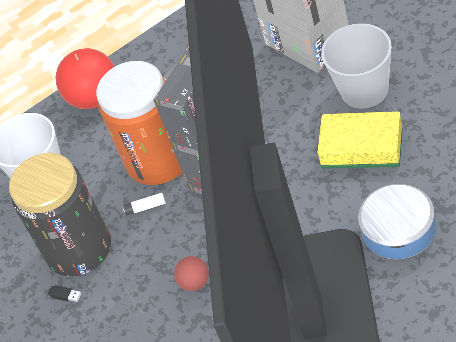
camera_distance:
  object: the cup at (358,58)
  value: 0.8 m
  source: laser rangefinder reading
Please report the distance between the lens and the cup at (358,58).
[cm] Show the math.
Distance ≈ 80.0 cm (given)
No estimate is needed, so the answer is 80.0 cm.
